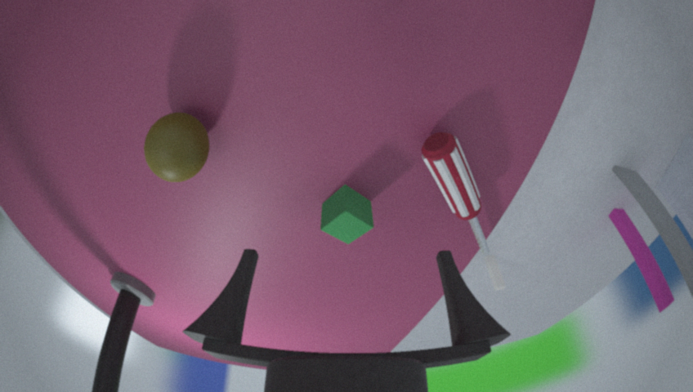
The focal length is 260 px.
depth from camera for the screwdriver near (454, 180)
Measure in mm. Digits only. 155
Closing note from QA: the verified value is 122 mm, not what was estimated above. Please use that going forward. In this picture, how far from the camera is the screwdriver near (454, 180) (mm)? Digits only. 122
